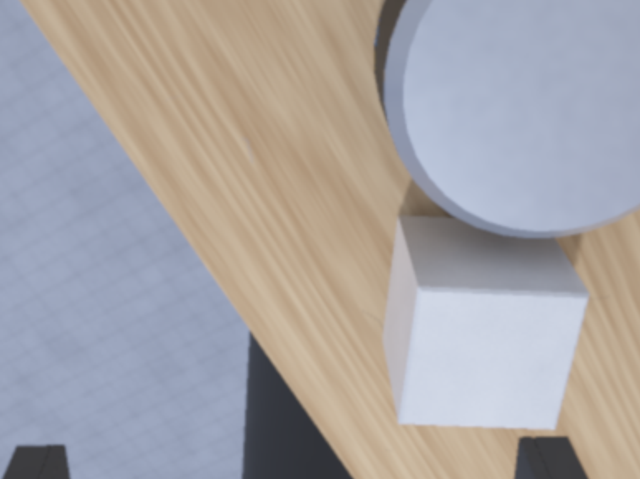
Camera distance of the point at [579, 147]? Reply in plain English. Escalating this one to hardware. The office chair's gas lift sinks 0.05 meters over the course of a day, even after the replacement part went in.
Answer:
It's roughly 0.21 meters from the lens.
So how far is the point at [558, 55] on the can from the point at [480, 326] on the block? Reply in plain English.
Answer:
Looks like 0.07 meters.
